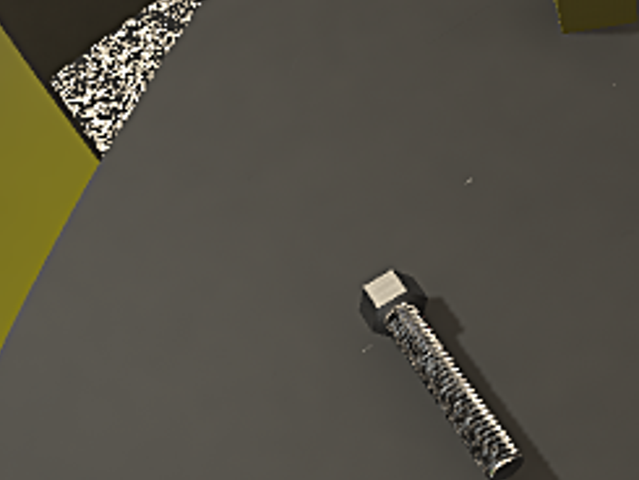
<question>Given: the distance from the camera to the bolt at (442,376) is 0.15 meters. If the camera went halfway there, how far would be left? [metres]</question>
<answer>0.075 meters</answer>
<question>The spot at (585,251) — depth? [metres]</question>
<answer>0.167 meters</answer>
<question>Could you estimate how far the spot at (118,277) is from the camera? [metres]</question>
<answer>0.222 meters</answer>
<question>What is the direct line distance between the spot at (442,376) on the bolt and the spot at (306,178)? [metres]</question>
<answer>0.088 meters</answer>
